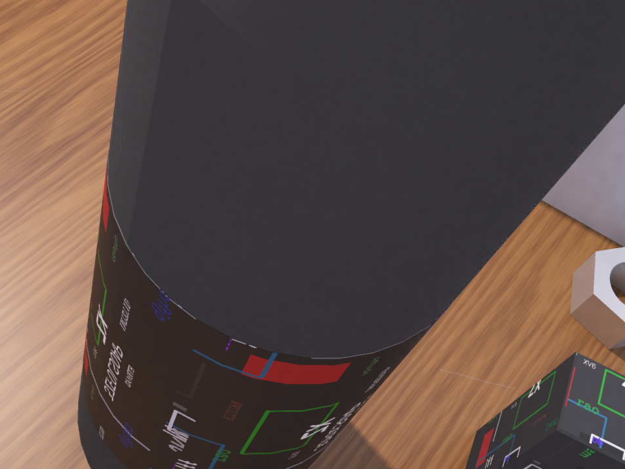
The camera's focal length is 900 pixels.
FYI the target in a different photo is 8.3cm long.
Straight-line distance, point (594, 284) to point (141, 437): 22.1cm.
